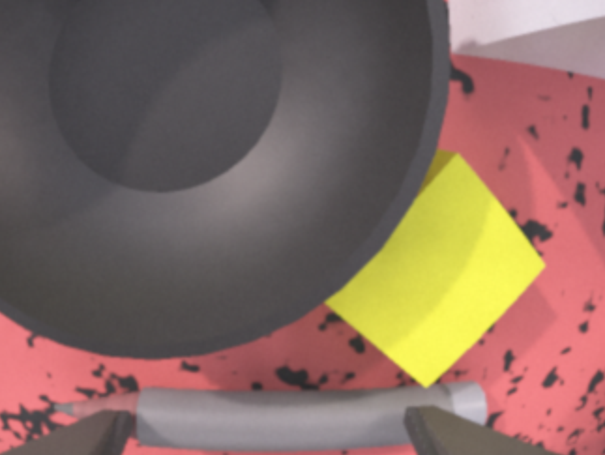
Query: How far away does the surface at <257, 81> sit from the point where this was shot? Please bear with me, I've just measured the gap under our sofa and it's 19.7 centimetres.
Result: 8.4 centimetres.
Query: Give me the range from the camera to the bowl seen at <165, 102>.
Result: 8.3 centimetres.
